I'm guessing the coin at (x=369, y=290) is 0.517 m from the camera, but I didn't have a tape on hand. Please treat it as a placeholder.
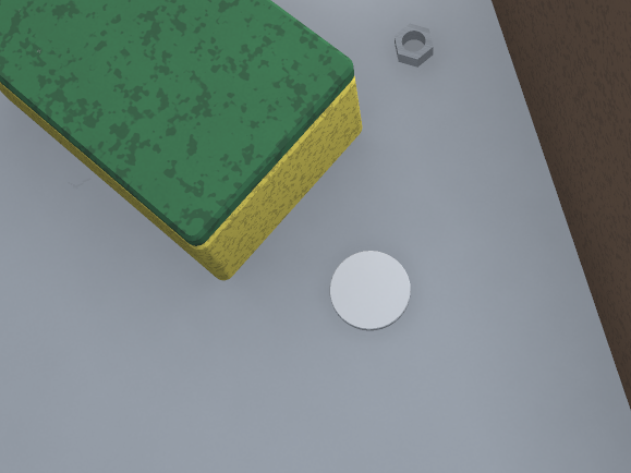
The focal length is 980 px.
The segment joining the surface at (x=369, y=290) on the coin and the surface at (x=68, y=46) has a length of 0.097 m.
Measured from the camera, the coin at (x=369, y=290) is 0.251 m away.
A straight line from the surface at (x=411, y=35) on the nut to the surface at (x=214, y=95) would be 0.068 m long.
